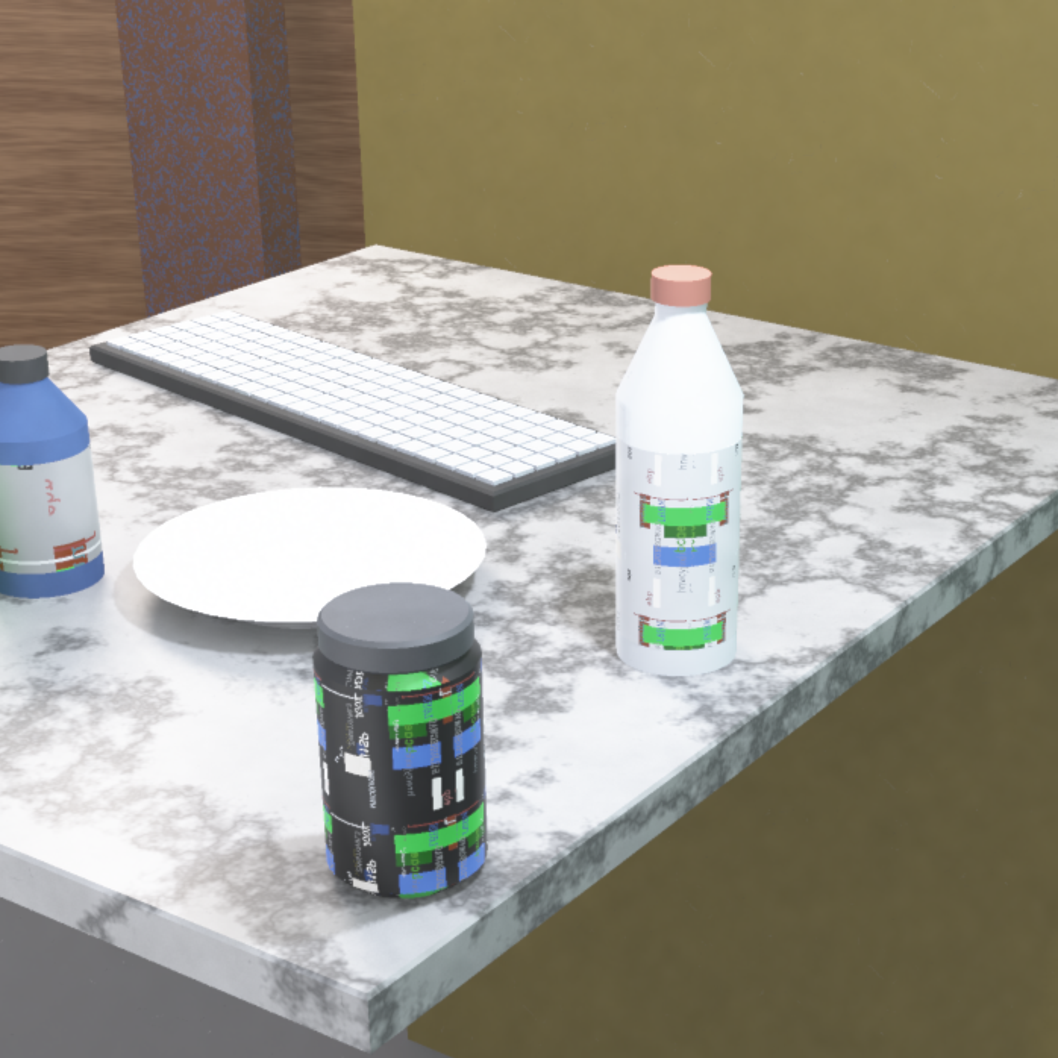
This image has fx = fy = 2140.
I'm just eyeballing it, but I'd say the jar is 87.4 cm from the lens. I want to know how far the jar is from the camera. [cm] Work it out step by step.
Actual size: about 6.9 cm
Opposite edges: (319, 743), (484, 736)
Size in pixels = sqrt((484 - 319)^2 + (743 - 736)^2) = 165 px
Distance = focal length * actual size / size in pixels = 2140 * 6.9 / 165 = 89.5 cm
